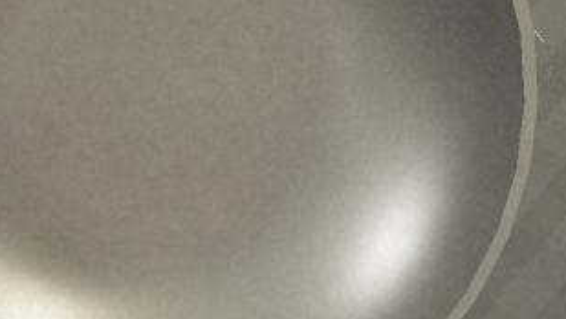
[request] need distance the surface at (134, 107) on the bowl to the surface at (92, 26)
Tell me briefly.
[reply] Approximately 25 millimeters.
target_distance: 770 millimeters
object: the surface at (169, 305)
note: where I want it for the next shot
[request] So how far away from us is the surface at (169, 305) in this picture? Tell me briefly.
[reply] The depth is 245 millimeters.
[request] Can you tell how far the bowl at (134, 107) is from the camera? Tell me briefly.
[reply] Approximately 236 millimeters.
